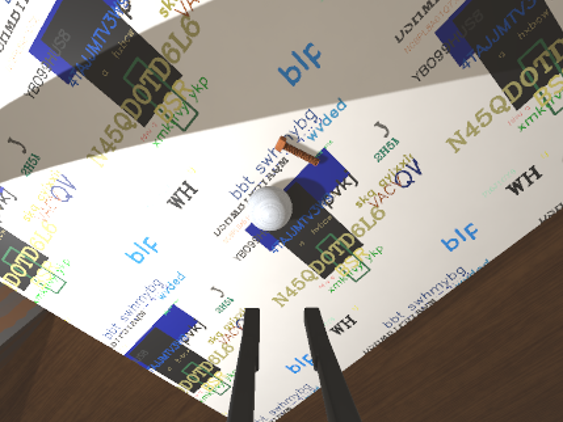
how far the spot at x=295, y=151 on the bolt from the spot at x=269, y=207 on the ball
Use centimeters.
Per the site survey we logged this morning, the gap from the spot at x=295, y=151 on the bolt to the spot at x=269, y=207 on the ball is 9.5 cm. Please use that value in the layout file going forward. 9.5
